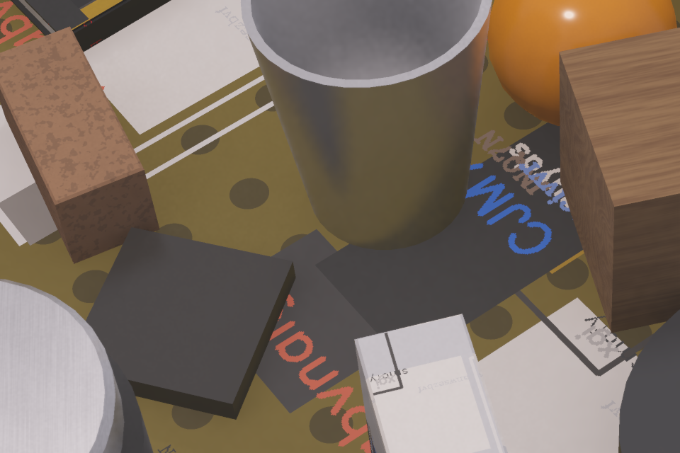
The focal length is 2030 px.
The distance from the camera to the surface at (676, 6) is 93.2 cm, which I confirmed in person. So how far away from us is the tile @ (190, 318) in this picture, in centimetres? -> 83.2 cm
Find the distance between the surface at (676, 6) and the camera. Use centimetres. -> 93.2 cm
